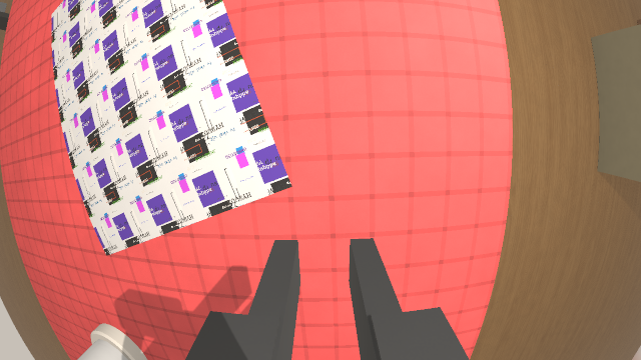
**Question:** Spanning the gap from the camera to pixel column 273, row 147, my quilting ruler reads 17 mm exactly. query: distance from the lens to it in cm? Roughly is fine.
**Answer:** That 17 mm doesn't fit this picture. I'd estimate 17 centimetres.

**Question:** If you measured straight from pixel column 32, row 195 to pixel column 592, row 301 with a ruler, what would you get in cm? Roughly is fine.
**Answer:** 250 centimetres.

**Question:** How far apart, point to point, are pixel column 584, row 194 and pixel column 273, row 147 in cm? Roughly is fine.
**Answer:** 155 centimetres.

